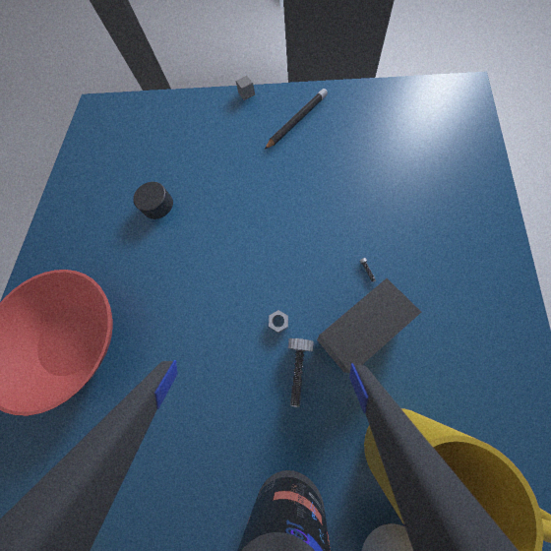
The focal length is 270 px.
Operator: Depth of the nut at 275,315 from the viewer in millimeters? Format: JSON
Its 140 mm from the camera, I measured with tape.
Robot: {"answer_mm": 140}
